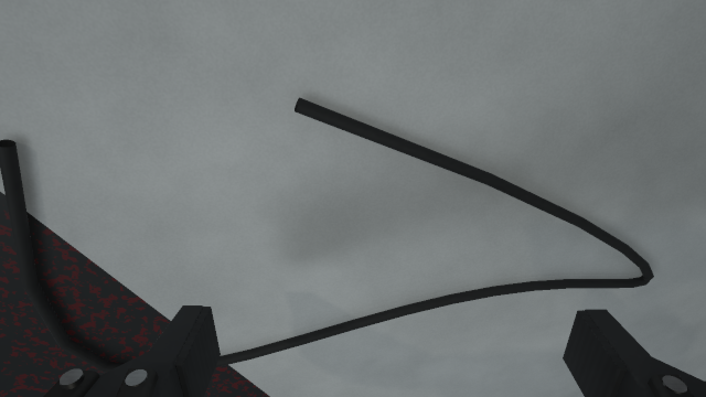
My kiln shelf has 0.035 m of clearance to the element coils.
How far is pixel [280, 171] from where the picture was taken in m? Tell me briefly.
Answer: The camera is separated from pixel [280, 171] by 0.129 m.
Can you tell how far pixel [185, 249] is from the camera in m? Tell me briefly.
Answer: Pixel [185, 249] is at a depth of 0.142 m.
